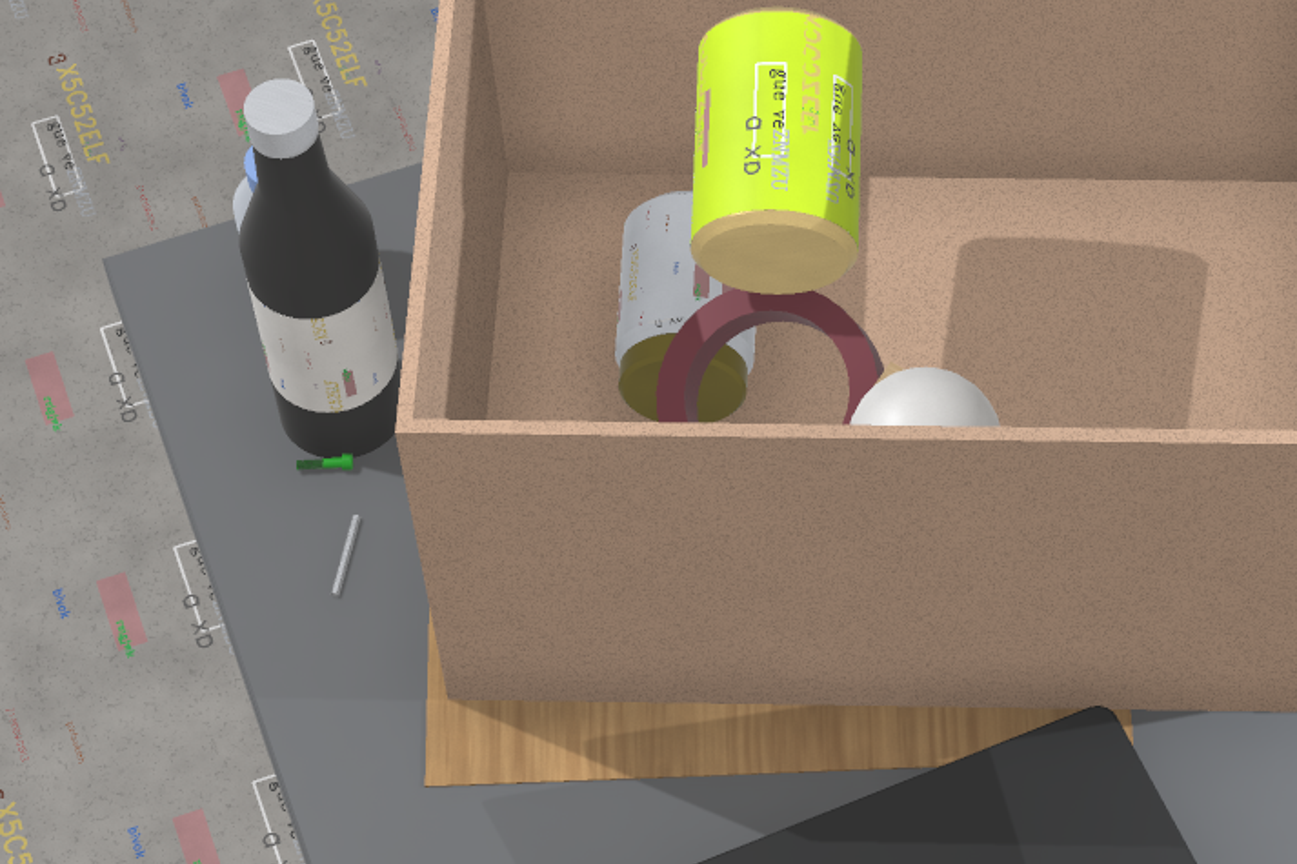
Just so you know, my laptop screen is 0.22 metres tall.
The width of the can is 0.07 metres.
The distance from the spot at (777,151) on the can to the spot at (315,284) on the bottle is 0.21 metres.
